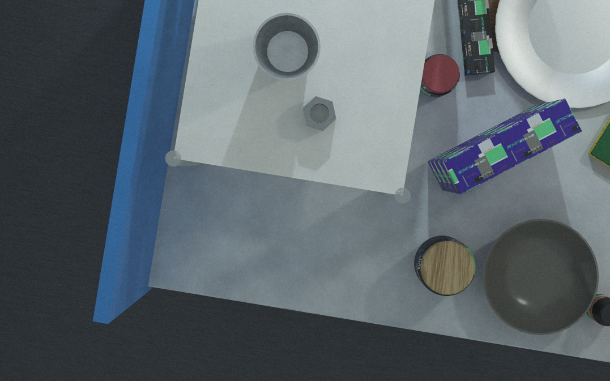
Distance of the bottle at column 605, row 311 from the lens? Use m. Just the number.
2.3
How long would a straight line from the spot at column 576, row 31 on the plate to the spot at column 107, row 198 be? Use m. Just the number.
1.2
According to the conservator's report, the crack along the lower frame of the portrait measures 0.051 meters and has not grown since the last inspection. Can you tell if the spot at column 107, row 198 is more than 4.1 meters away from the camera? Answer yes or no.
no
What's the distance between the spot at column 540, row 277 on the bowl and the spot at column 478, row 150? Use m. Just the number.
0.4
